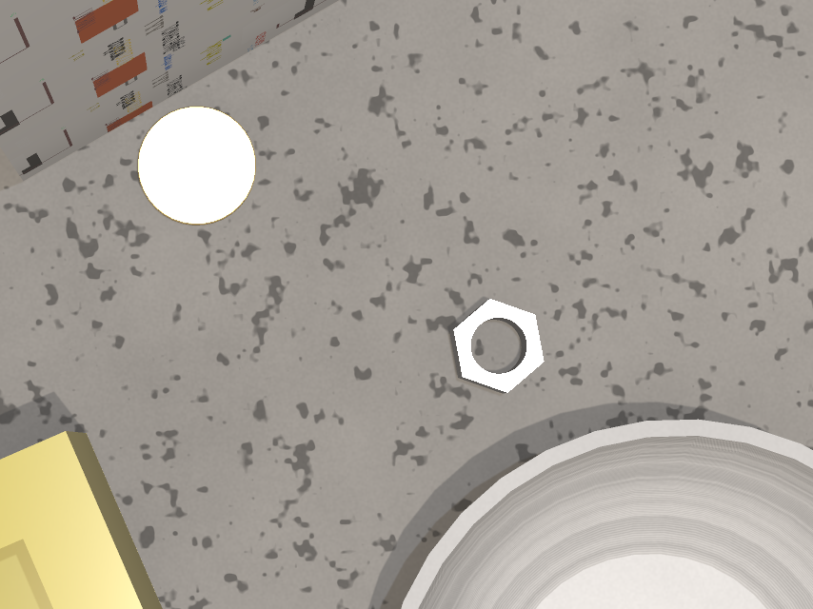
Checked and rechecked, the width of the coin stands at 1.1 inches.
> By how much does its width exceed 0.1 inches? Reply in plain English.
That would be 1 inch.
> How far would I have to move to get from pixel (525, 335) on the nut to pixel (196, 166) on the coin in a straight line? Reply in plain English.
3.4 inches
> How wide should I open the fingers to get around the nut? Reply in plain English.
0.8 inches wide.
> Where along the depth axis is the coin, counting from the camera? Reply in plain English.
23.5 inches.
